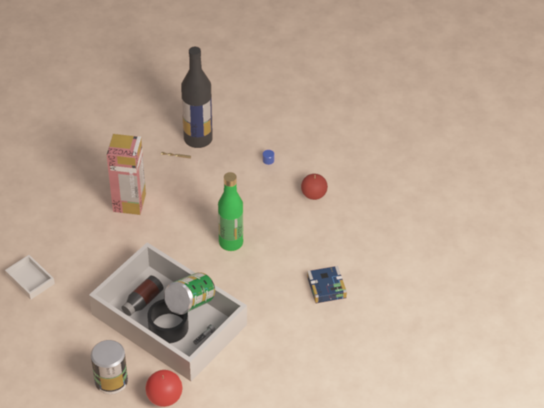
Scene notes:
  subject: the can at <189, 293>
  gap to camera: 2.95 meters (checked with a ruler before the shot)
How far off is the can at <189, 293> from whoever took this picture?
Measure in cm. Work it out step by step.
Depth = 295.0 cm (from the question)
There's nothing to calculate: the depth is 295.0 cm.
